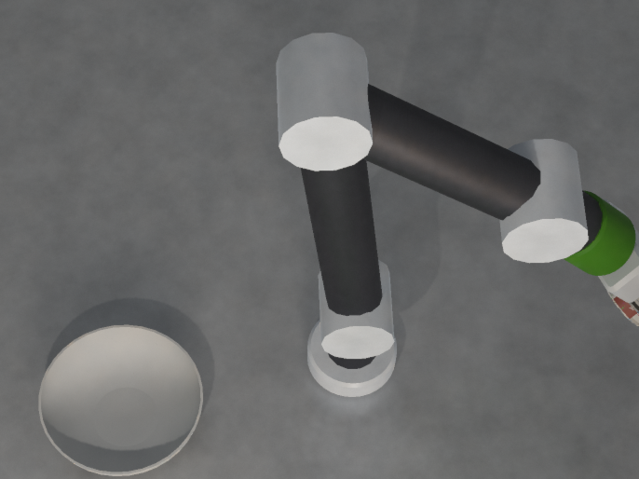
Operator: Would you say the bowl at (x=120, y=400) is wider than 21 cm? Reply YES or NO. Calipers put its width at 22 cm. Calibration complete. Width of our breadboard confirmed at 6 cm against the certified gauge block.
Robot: YES
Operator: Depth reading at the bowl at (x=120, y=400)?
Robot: 195 cm
